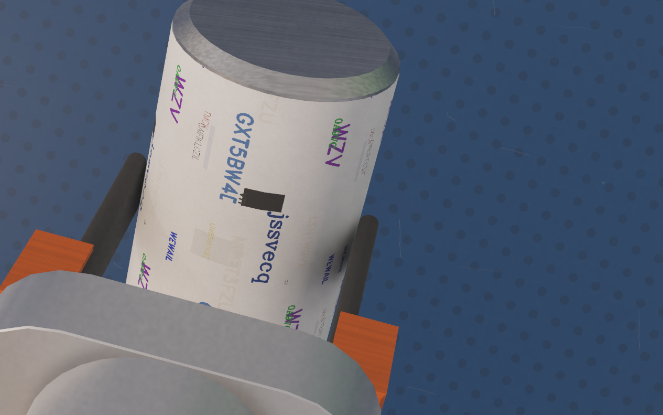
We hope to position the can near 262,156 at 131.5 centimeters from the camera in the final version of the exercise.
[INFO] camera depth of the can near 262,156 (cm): 39.2
